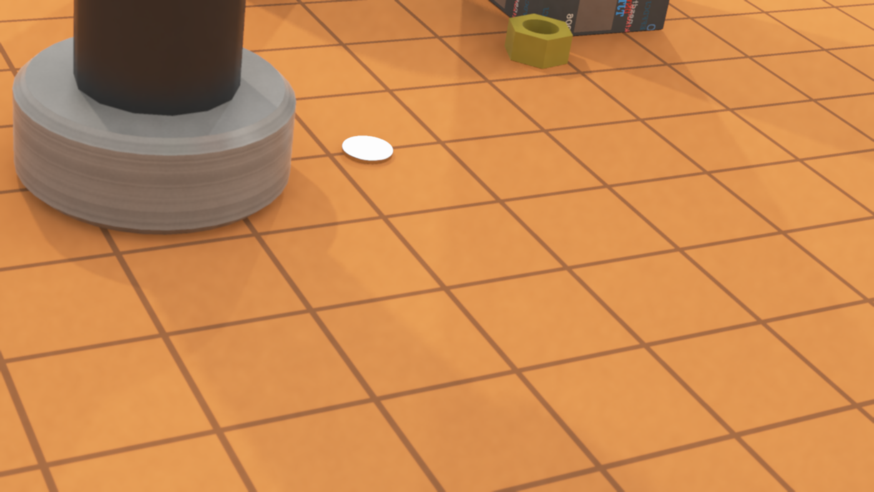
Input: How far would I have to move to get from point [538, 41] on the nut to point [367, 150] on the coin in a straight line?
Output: 122 mm.
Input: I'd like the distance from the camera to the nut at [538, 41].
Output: 617 mm.
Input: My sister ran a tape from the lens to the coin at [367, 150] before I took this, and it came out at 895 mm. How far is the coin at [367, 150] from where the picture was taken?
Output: 895 mm.
